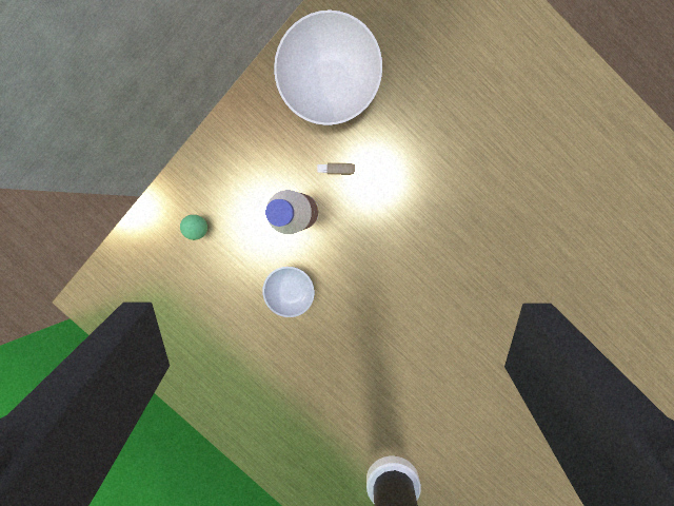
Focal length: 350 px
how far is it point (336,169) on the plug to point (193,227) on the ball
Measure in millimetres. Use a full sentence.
Measured point to point, point (336,169) on the plug and point (193,227) on the ball are 232 millimeters apart.
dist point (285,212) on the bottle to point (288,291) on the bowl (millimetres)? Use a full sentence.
The distance from point (285,212) on the bottle to point (288,291) on the bowl is 213 millimeters.
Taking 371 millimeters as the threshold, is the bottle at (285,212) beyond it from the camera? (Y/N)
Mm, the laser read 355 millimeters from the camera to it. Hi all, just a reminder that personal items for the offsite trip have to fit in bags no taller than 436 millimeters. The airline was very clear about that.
N.
